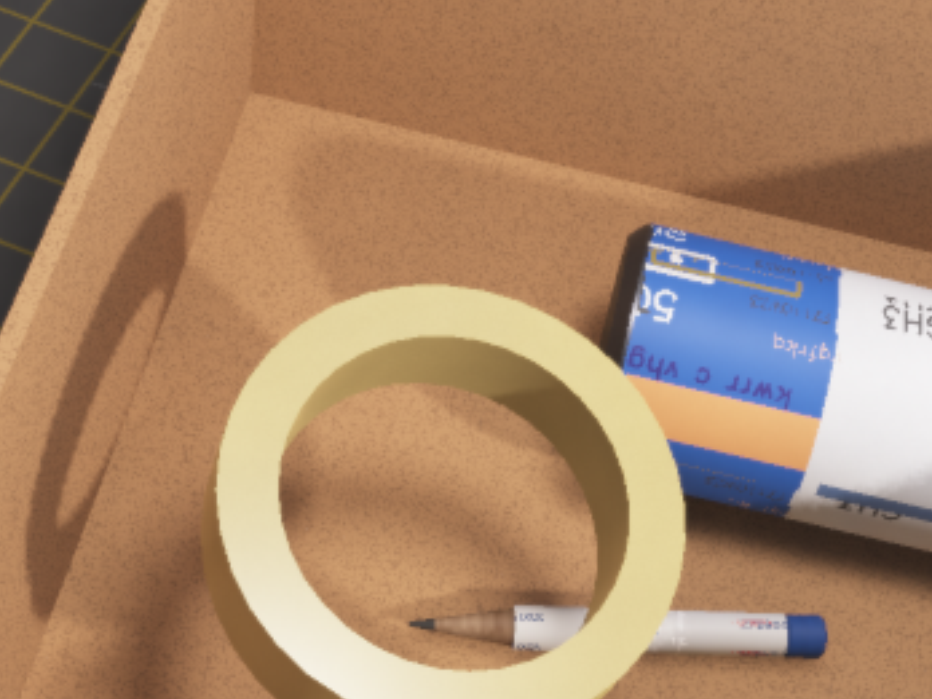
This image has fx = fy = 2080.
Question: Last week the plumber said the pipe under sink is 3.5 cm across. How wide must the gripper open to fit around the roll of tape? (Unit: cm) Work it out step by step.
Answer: Depth ~ 43.3 cm
Endpoints: (269, 356), (606, 693)
Size in pixels = sqrt((606 - 269)**2 + (693 - 356)**2) = 477 px
True size = depth * size in pixels / focal length = 43.3 * 477 / 2080 = 9.9 cm
